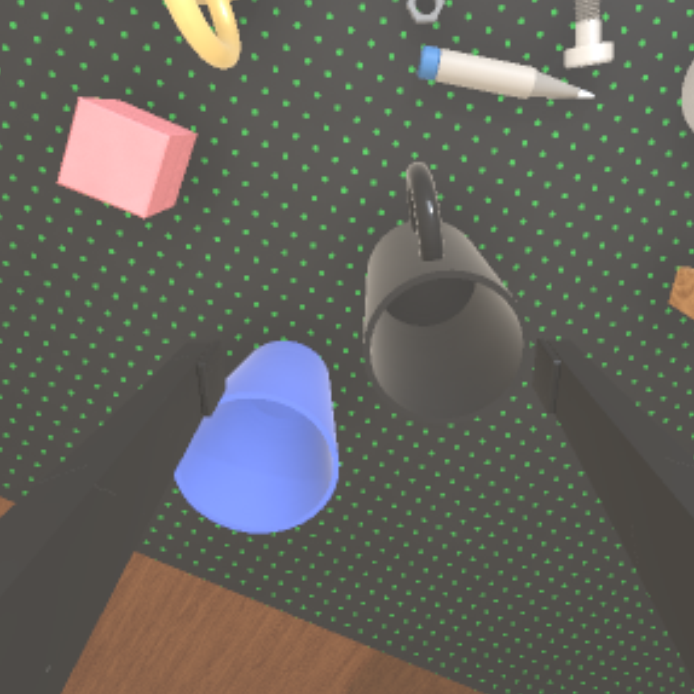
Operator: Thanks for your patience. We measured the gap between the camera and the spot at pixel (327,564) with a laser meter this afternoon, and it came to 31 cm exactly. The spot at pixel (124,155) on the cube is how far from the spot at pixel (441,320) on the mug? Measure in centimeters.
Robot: 14.6
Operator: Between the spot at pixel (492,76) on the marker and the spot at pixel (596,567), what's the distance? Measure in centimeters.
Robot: 26.9
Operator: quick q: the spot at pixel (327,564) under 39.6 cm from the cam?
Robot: Yes
